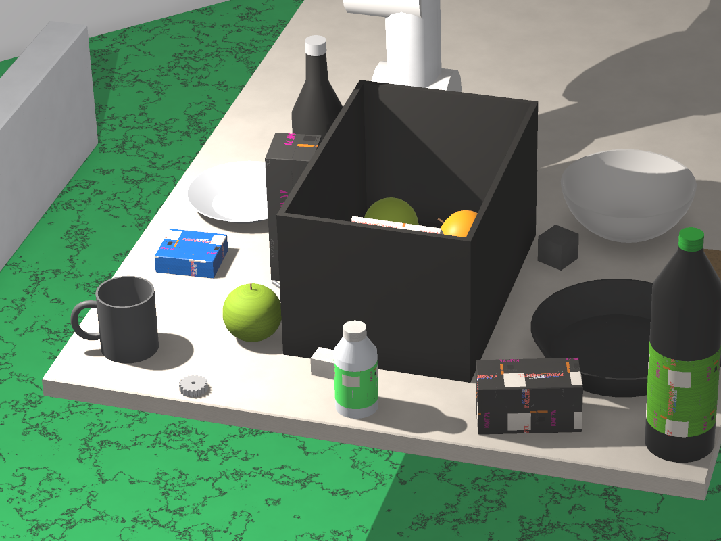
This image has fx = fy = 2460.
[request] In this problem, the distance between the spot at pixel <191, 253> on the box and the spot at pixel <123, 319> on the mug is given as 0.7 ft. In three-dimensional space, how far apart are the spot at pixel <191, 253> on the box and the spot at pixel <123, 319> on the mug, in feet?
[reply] 0.7
